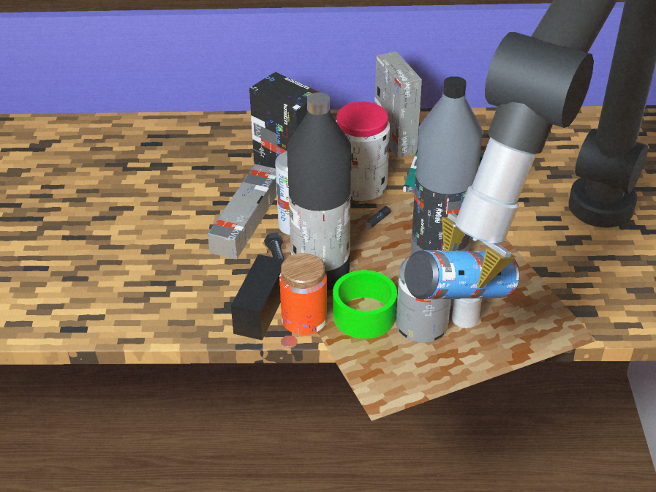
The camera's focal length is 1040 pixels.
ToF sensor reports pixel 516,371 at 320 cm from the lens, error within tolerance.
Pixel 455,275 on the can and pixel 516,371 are 179 cm apart.
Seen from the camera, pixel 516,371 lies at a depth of 320 cm.
